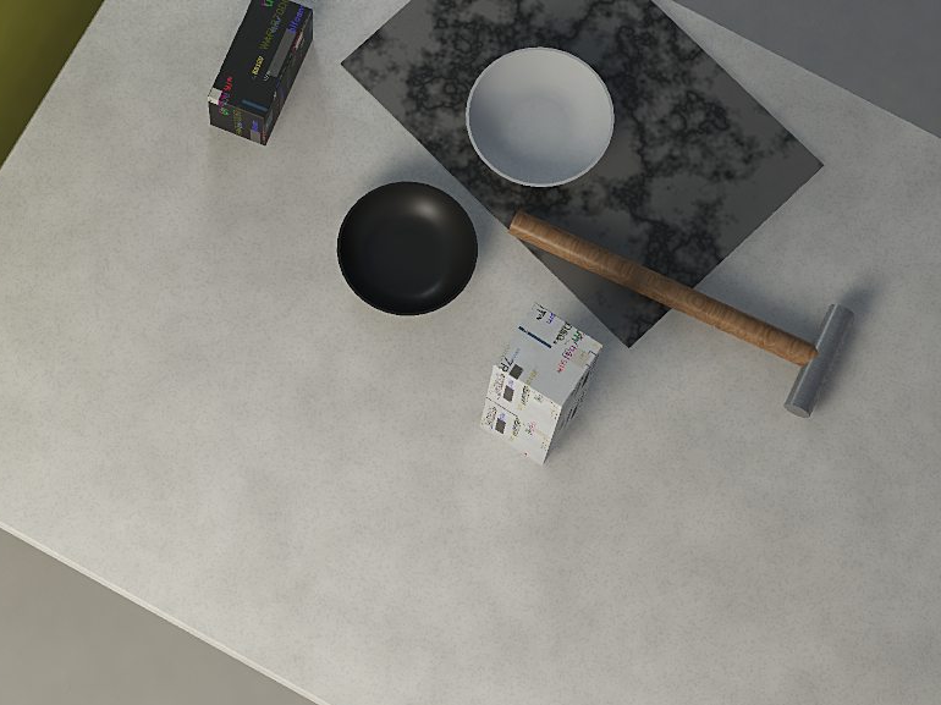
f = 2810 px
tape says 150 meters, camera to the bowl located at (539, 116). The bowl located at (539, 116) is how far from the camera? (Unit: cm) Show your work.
150 meters can't be right, so I'll go by the picture.
Physical size ≈ 14.4 cm
Edge pixels: (466, 117), (614, 117)
Size in pixels = 614 − 466 = 148 px
Depth = focal length × physical size ÷ size in pixels = 2810 × 14.4 ÷ 148 = 273.4 cm
